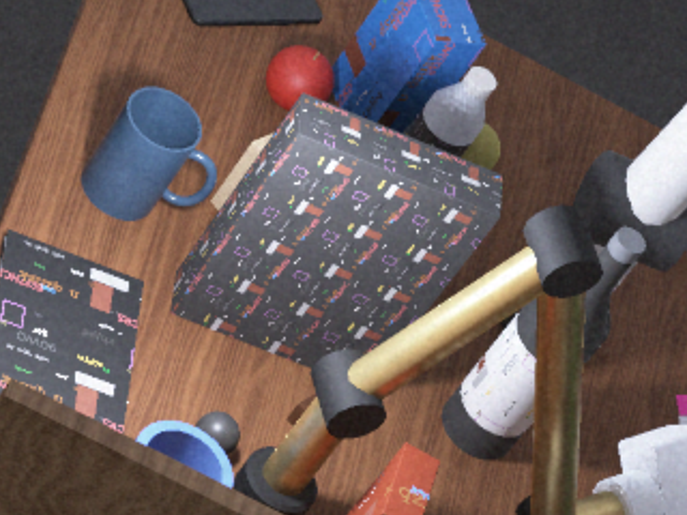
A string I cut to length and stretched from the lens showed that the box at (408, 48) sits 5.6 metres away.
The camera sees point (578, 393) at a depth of 5.08 metres.
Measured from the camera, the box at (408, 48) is 5.6 metres away.
